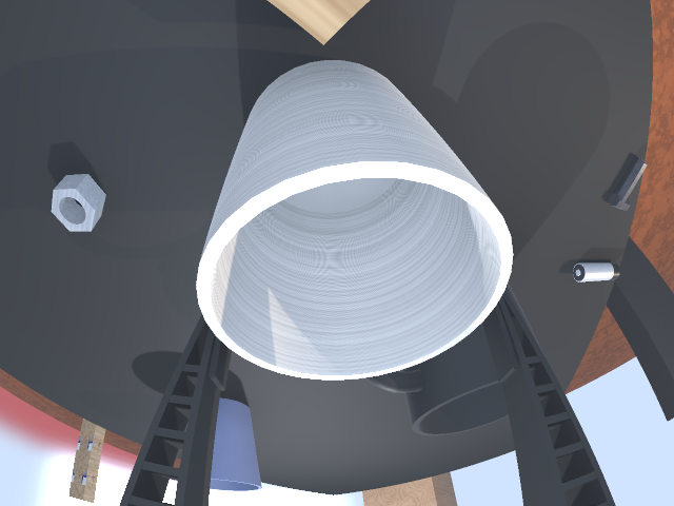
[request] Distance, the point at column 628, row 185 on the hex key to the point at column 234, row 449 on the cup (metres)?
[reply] 0.375m
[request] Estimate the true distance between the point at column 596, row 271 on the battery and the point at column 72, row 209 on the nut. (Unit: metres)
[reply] 0.344m
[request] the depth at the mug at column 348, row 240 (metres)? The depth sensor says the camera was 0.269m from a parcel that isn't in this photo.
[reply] 0.143m
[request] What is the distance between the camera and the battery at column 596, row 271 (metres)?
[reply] 0.205m
